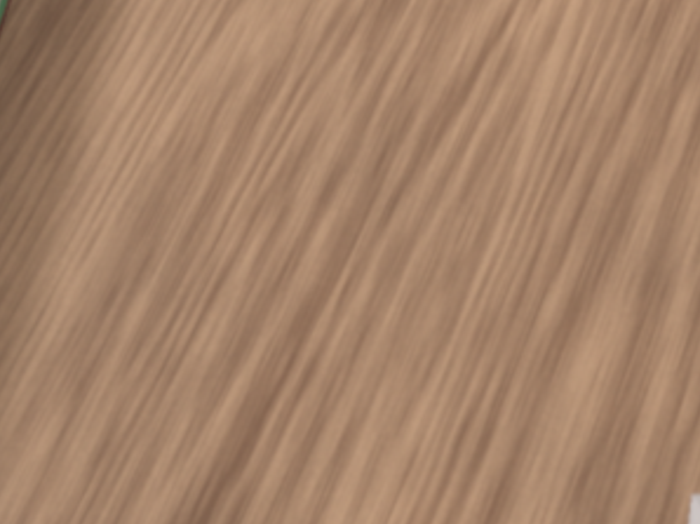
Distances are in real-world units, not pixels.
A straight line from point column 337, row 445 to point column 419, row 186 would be 1.6 inches long.
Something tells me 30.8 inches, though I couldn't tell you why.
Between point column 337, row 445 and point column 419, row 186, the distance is 1.6 inches.
